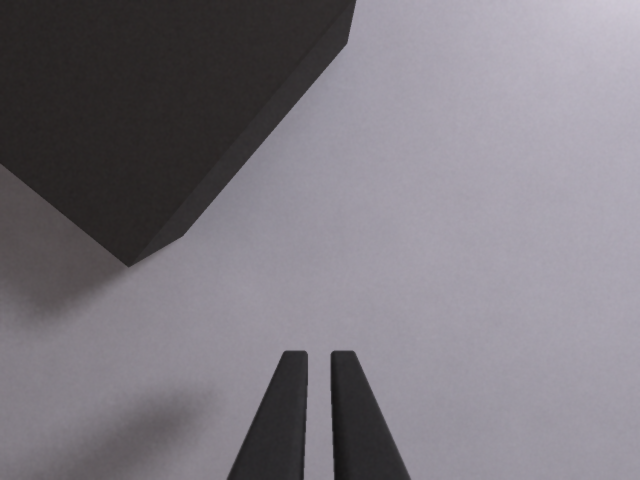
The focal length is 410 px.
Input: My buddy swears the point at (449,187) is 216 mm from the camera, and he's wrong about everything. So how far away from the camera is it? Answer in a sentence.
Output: The depth is 155 mm.
